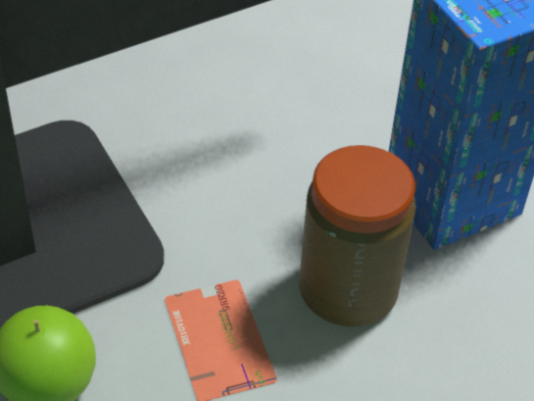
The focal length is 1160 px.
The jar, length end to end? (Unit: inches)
4.9 in.

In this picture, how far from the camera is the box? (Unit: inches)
28 in.

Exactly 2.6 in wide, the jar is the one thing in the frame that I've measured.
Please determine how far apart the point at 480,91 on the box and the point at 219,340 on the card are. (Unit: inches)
9.3 in.

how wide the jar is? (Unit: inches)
2.6 in.

